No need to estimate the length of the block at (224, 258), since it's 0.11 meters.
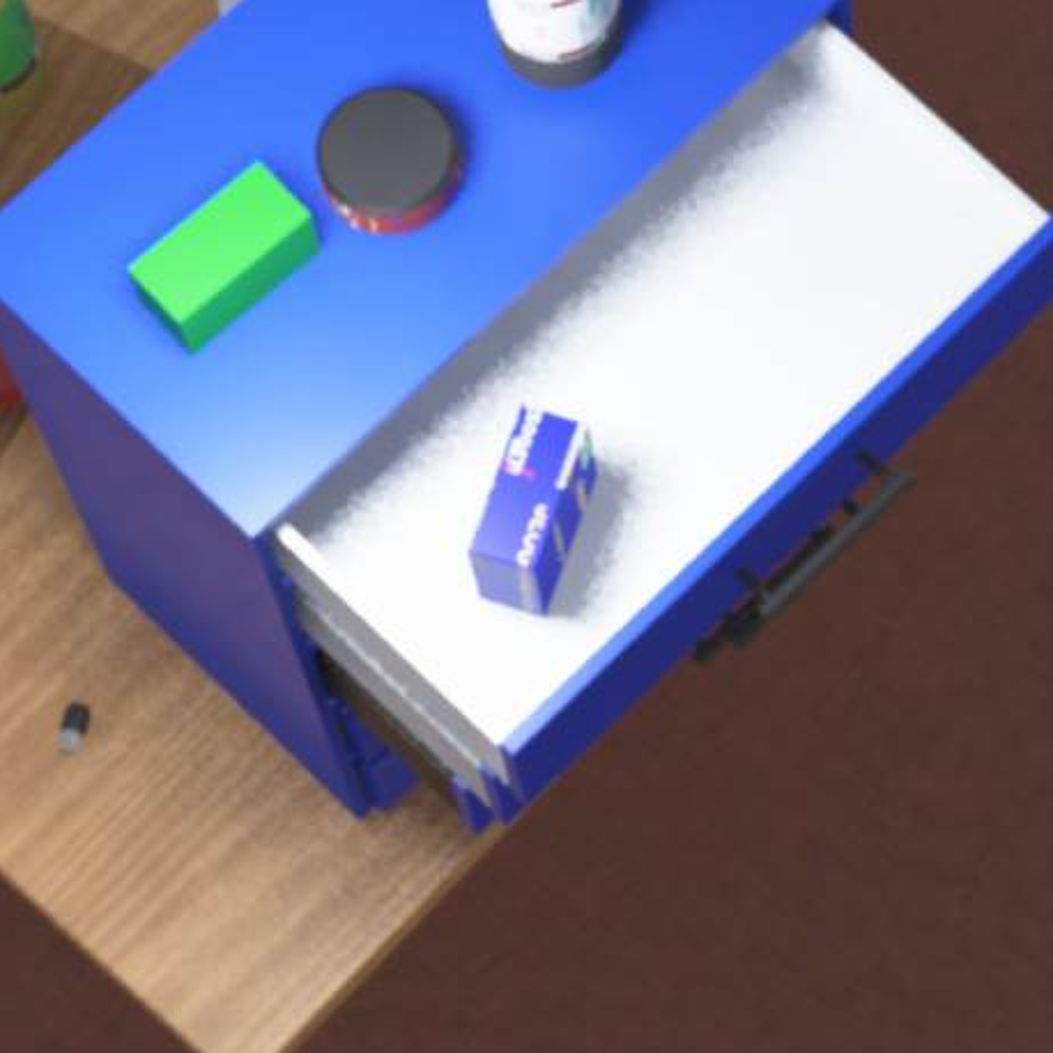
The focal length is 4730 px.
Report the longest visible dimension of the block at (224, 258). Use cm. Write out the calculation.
True size = 11.0 cm (as stated)
Answer: 11.0 cm
